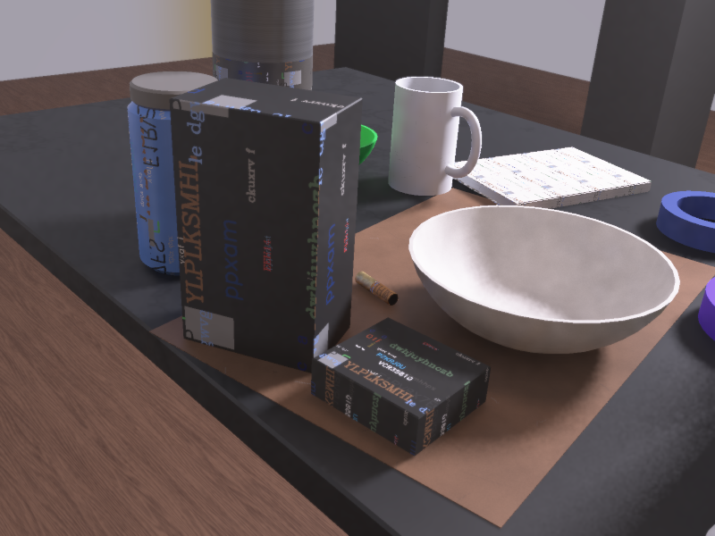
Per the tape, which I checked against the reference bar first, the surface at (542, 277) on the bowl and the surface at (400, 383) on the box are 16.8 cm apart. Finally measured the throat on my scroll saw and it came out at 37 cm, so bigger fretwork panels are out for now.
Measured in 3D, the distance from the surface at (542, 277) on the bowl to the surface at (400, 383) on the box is 16.8 cm.
